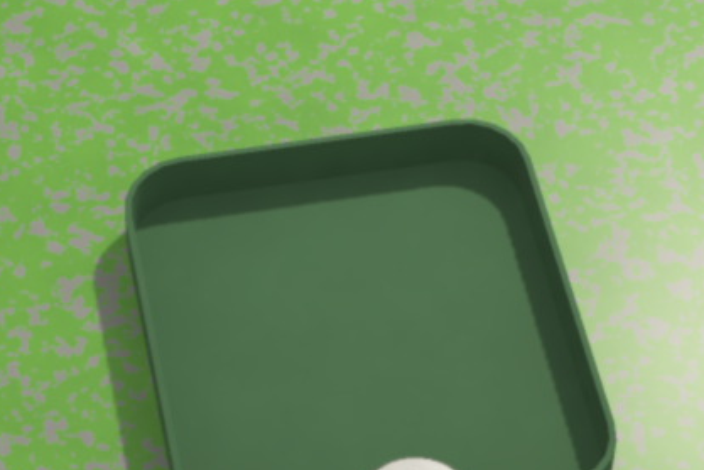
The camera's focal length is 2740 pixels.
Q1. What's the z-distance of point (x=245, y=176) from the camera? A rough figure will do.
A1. 1.7 m

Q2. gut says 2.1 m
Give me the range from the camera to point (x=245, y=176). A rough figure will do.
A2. 1.7 m

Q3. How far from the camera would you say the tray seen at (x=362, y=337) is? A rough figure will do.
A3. 1.6 m

